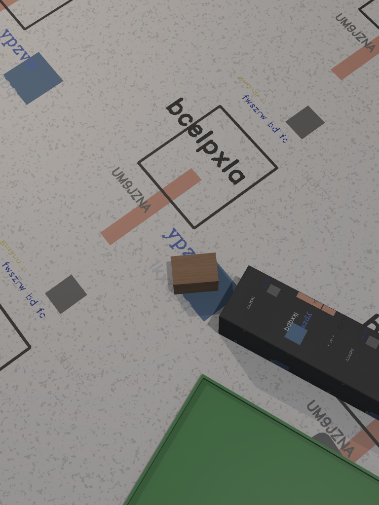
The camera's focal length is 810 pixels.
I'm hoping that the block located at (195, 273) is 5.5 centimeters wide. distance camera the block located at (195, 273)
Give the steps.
Actual size: about 5.0 cm
Endpoints: (172, 275), (217, 271)
Size in pixels = sqrt((217 - 172)^2 + (275 - 271)^2) = 45 px
Depth = focal length * actual size / size in pixels = 810 * 5.0 / 45 = 90.0 cm
